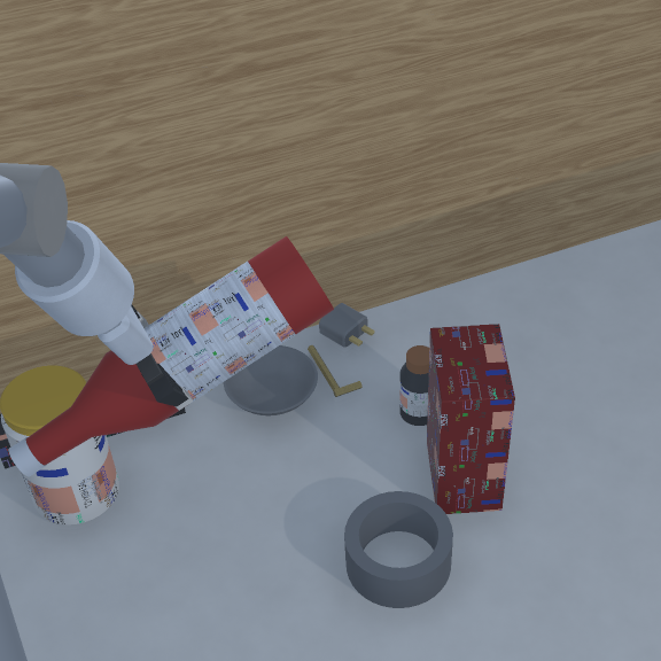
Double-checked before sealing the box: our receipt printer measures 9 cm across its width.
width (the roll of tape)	10 cm
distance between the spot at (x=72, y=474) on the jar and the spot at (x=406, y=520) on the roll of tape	33 cm
